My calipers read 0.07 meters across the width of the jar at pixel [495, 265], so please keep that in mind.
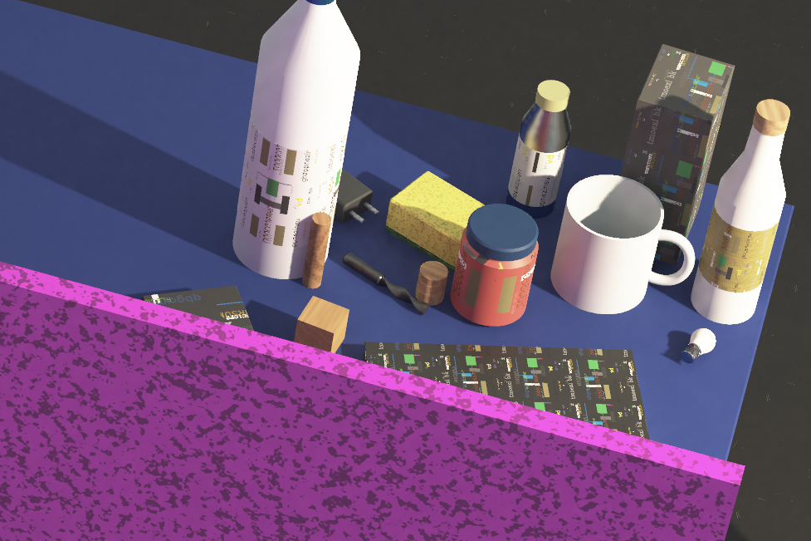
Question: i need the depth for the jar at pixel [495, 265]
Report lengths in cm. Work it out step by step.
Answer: True span: about 7.0 cm, as given
Opposite edges: (457, 257), (532, 272)
Span in the image = sqrt((532 - 457)^2 + (272 - 257)^2) = 76 px
Focal length: about 3730 px
Distance from the camera = focal length * true span / span in the image = 3730 * 7.0 / 76 = 343.6 cm
